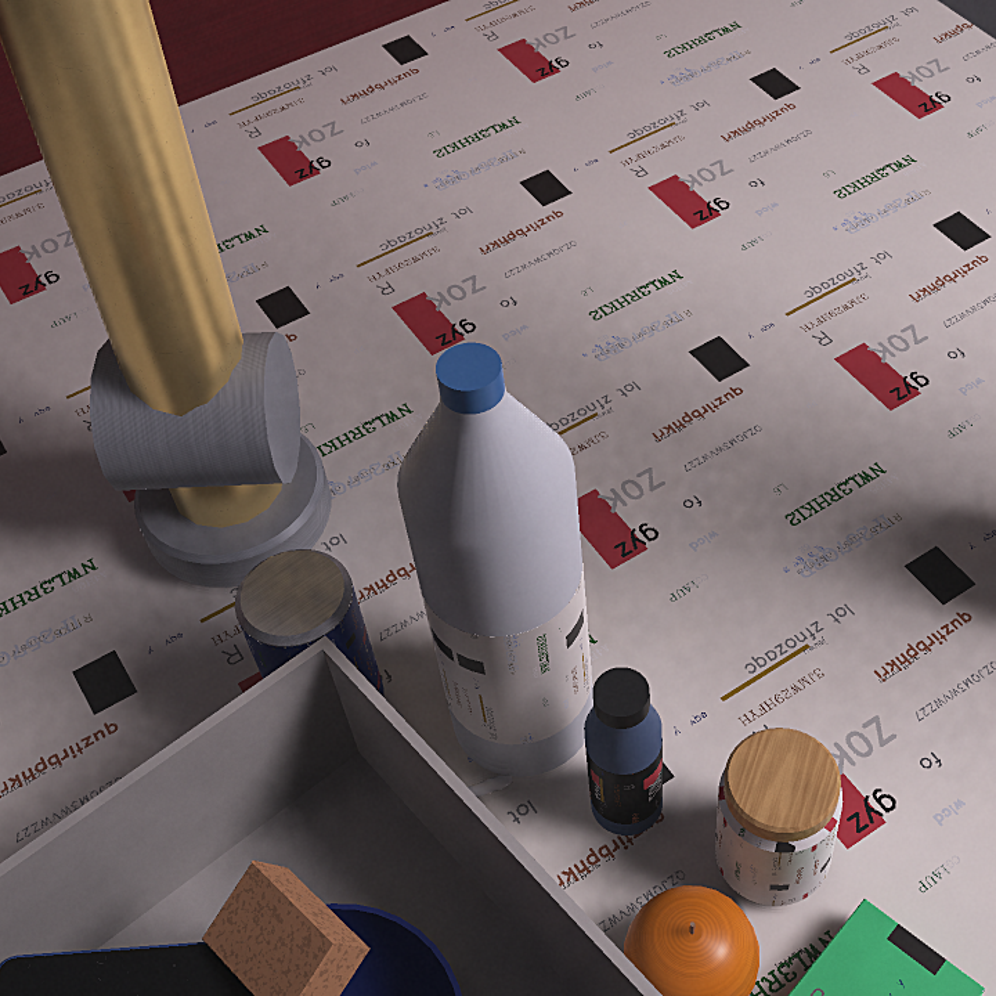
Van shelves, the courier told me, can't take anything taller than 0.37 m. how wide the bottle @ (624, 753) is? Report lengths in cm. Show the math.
Depth ≈ 77.2 cm
Edges: (585, 751), (661, 751)
Apparent span = 661 - 585 = 76 px
Focal length ≈ 1430 px
Actual span = depth × apparent span / focal length = 77.2 × 76 / 1430 = 4.1 cm
